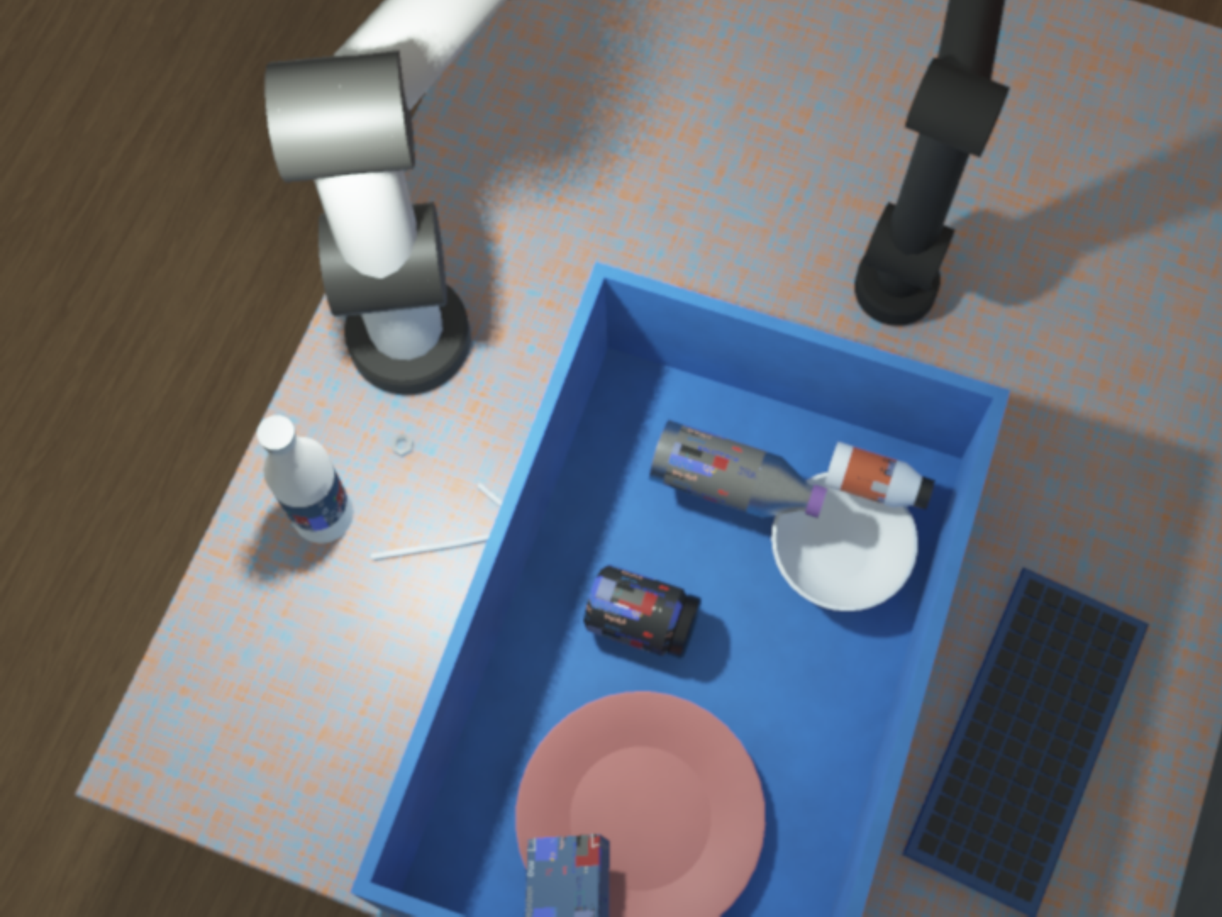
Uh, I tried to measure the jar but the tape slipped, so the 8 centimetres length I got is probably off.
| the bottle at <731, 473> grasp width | 6 centimetres. |
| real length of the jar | 10 centimetres. |
